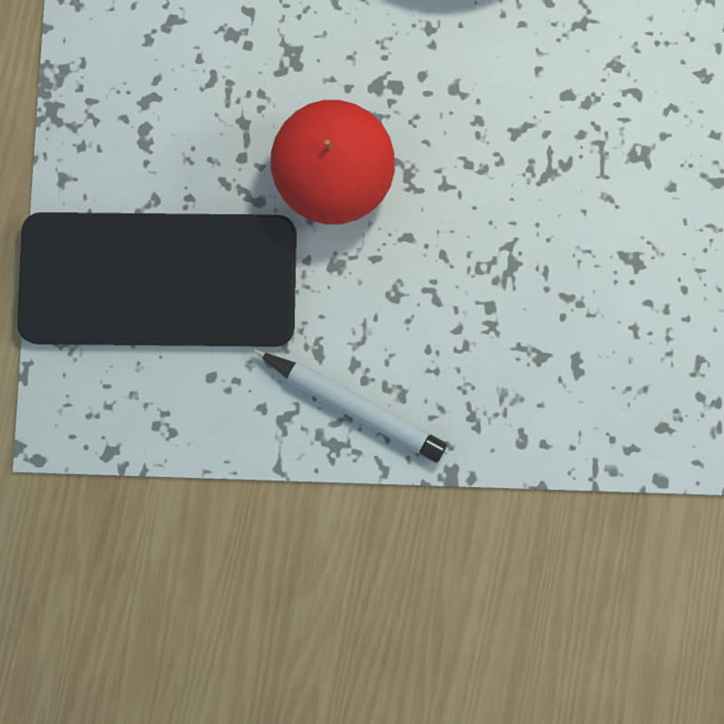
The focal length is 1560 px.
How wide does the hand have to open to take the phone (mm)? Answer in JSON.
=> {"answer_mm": 71}
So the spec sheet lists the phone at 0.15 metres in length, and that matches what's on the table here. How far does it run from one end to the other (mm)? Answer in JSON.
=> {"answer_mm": 150}
